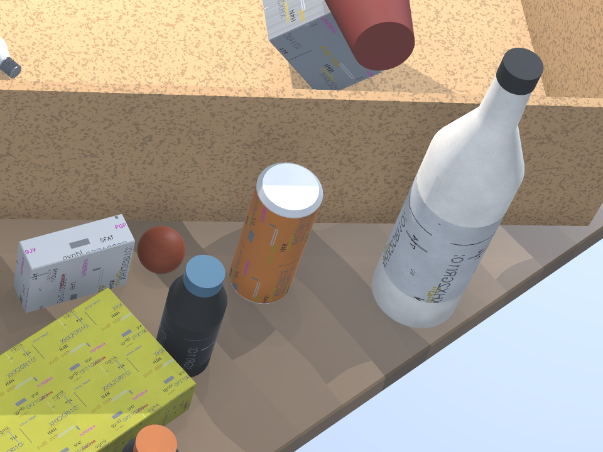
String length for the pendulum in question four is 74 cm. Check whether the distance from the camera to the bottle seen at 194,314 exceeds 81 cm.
Yep
